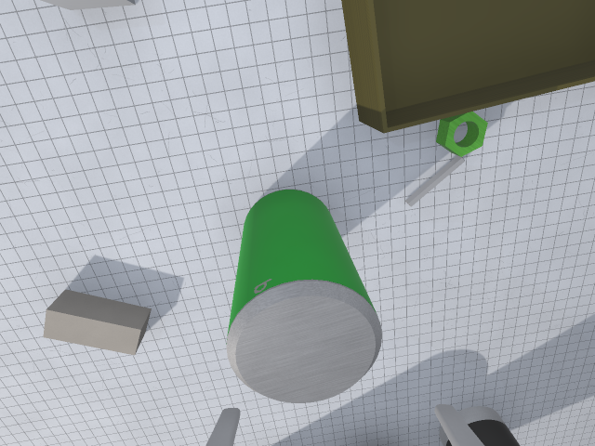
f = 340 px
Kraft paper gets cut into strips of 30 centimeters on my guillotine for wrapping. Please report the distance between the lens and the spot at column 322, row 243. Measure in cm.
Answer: 16.2
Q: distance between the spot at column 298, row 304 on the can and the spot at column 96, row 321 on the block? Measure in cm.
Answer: 18.6
